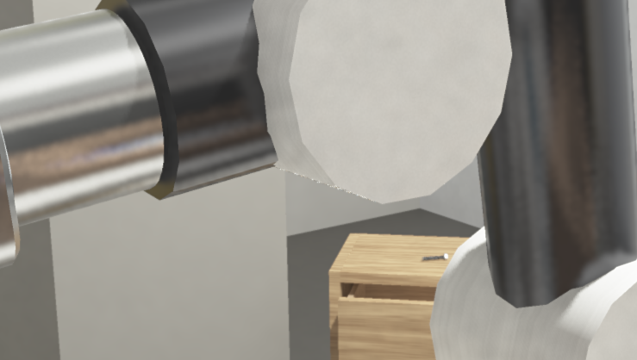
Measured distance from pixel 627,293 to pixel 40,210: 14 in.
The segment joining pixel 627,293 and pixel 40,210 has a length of 14 in.
